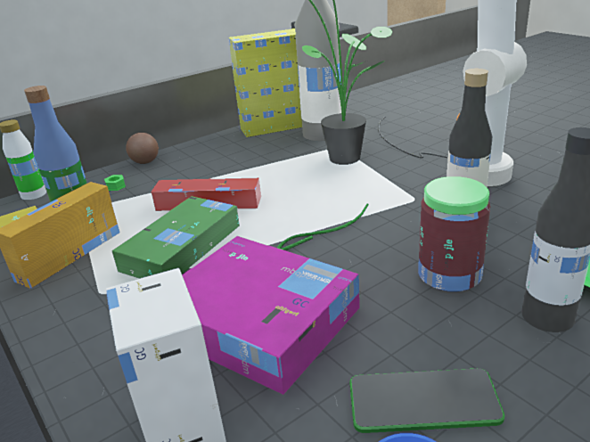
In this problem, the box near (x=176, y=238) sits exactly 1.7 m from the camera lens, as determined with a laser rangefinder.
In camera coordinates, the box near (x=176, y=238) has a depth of 1.7 m.
